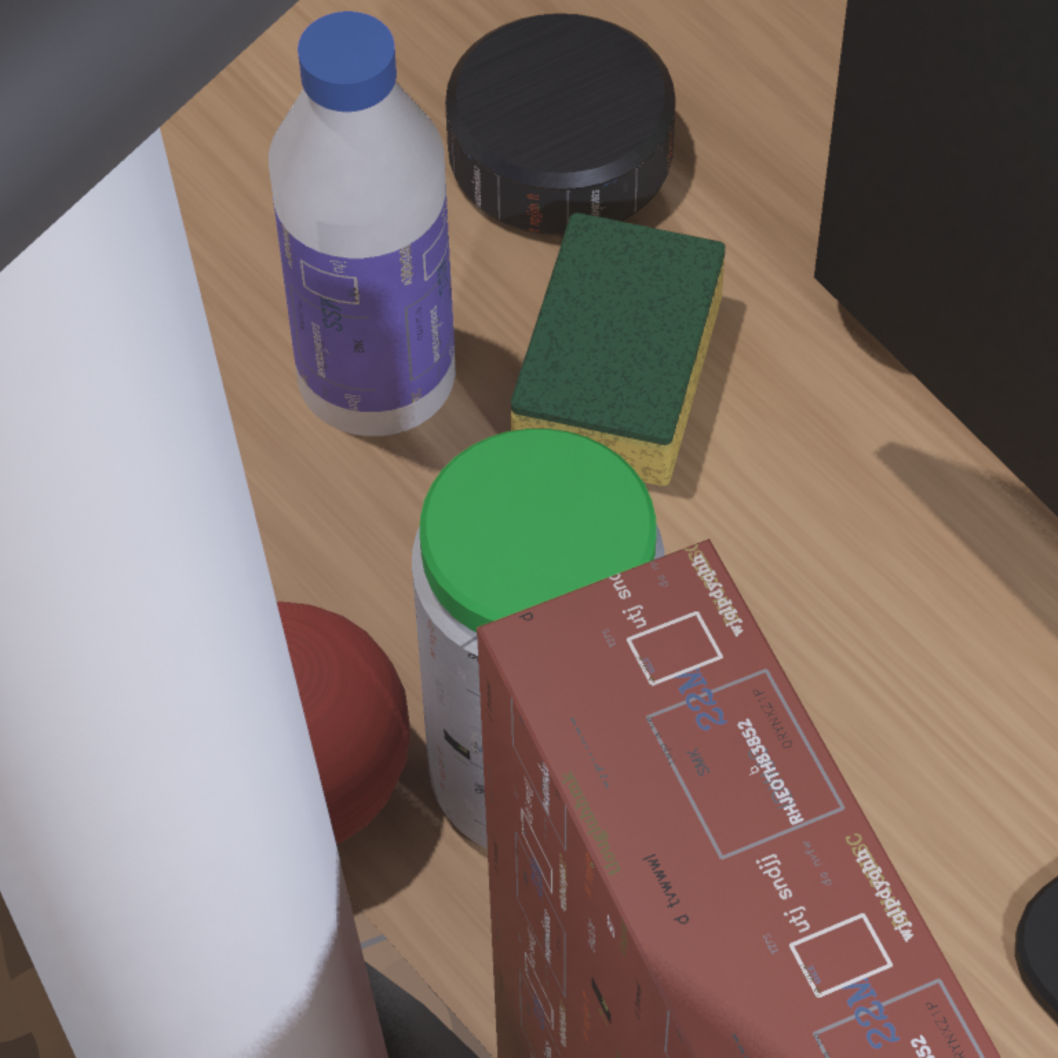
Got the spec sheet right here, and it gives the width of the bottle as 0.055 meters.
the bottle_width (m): 0.055
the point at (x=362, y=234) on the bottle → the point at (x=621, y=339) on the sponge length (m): 0.118
